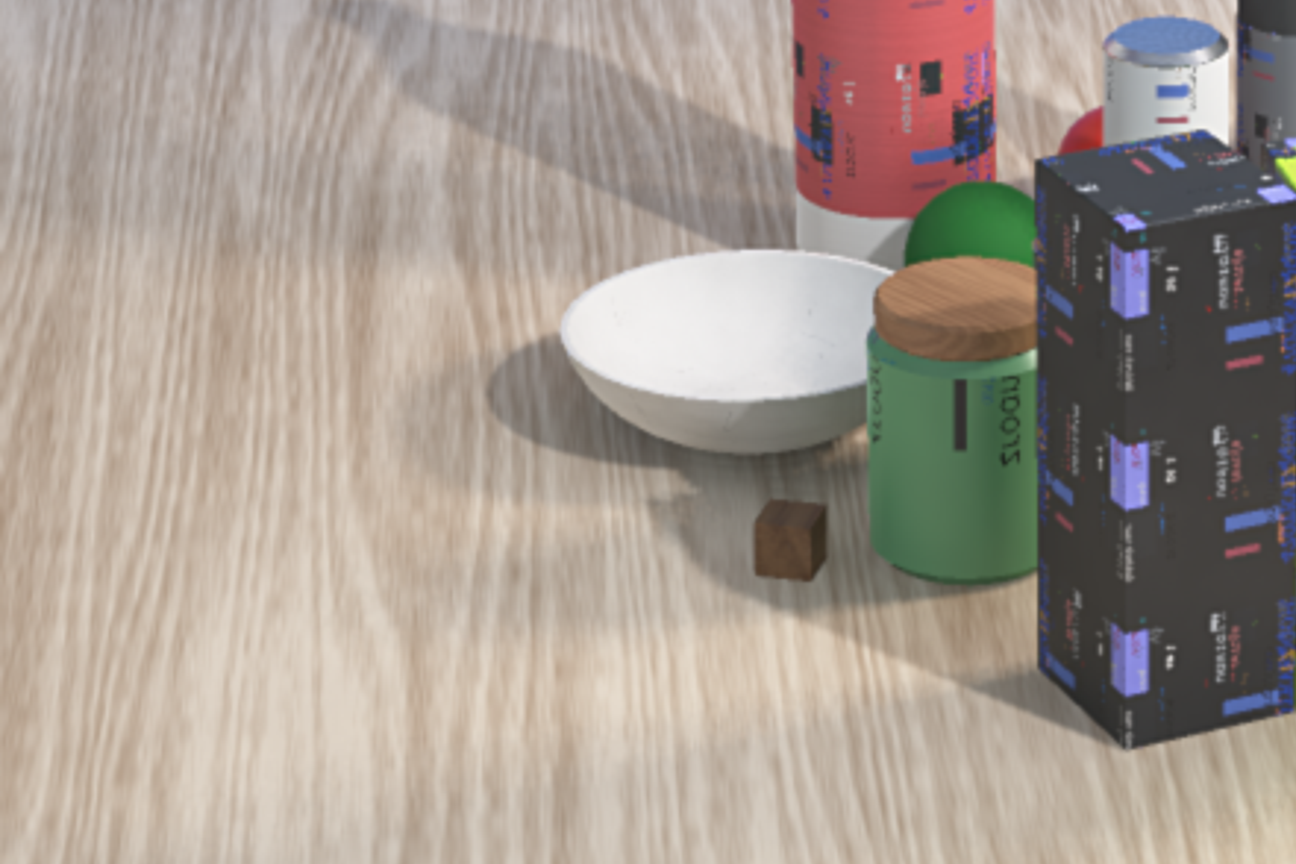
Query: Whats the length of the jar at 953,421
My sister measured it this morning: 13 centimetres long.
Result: 13 centimetres
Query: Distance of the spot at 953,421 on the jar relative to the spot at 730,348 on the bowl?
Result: 25 centimetres
